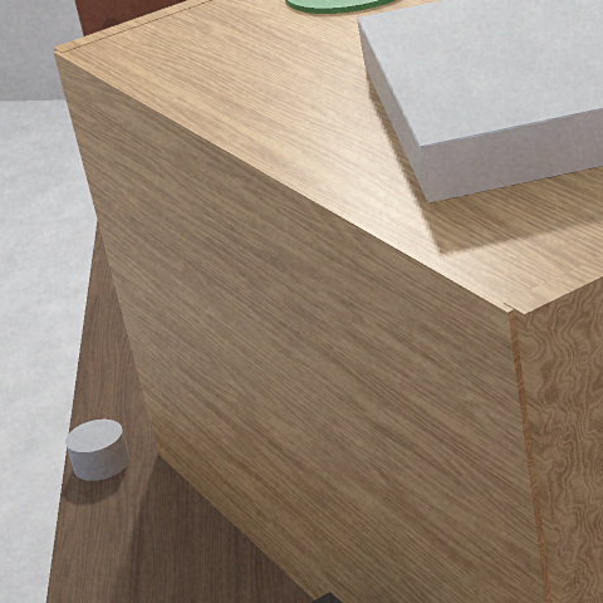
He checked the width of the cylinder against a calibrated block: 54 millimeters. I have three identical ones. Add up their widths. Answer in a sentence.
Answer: That comes to 162 millimeters.
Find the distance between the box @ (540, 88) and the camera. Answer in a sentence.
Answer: The box @ (540, 88) has a depth from the camera of 1098 millimeters.
